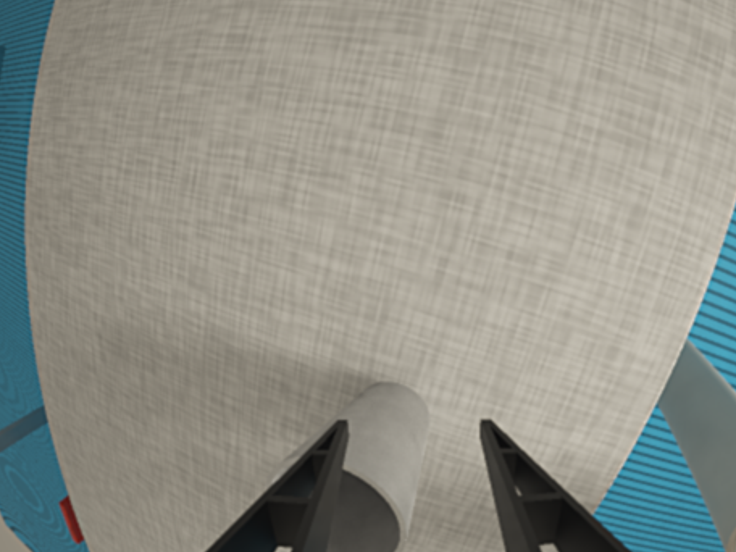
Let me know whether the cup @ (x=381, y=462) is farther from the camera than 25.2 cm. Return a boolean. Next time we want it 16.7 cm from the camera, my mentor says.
false

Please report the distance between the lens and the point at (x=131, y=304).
Roughly 36.1 cm.

